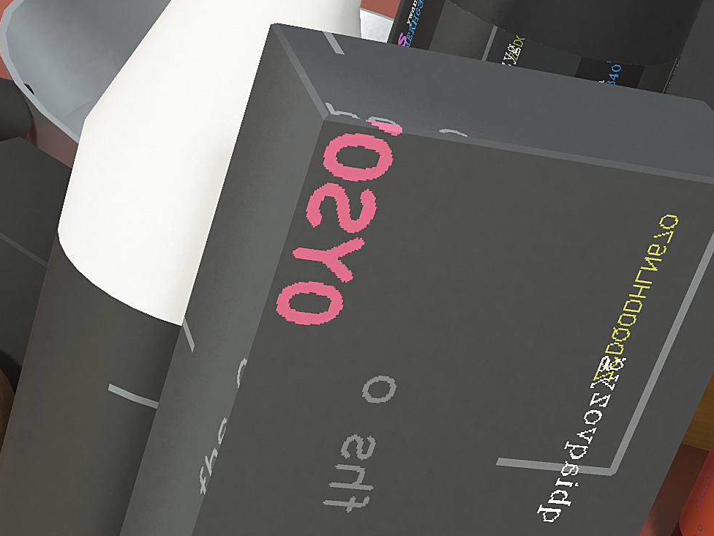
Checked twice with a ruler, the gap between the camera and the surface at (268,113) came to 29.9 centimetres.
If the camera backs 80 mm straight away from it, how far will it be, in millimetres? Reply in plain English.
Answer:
Going by the figure you gave, it's 379 mm.
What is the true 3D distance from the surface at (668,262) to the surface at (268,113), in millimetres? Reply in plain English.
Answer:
The 3D distance between the surface at (668,262) and the surface at (268,113) comes to 71 mm.
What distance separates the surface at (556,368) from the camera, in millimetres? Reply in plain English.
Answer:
The camera is separated from the surface at (556,368) by 312 mm.
